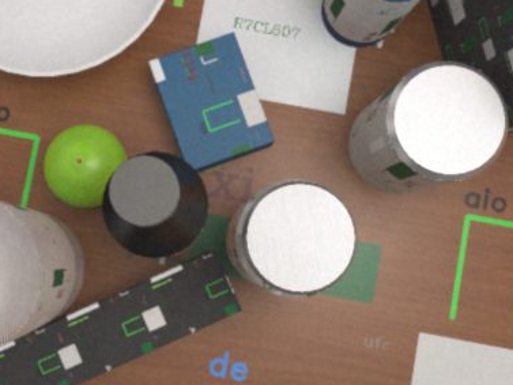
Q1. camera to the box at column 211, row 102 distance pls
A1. Roughly 0.507 metres.

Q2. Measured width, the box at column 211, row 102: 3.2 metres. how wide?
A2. 3.2 metres can't be right. It looks like about 0.067 metres.

